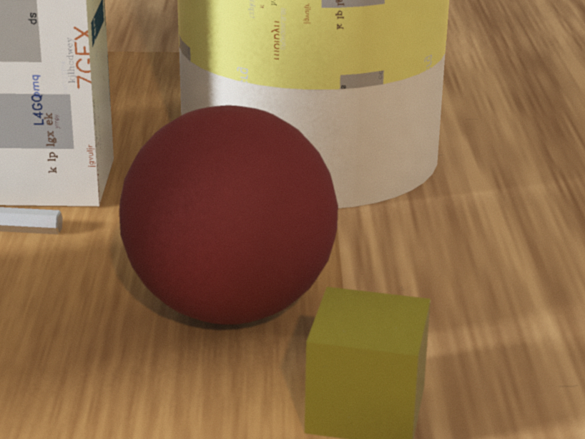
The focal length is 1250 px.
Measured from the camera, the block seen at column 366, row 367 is 28 centimeters away.
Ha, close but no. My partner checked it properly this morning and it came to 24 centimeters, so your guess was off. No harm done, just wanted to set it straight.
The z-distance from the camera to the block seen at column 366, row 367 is 24 centimeters.
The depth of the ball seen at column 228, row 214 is 26 centimeters.
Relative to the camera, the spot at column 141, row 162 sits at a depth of 27 centimeters.
